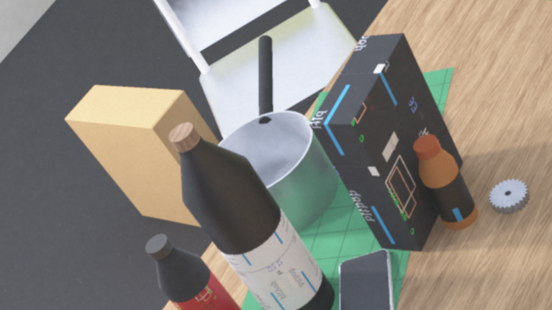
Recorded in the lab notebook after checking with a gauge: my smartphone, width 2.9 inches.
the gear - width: 1.9 inches
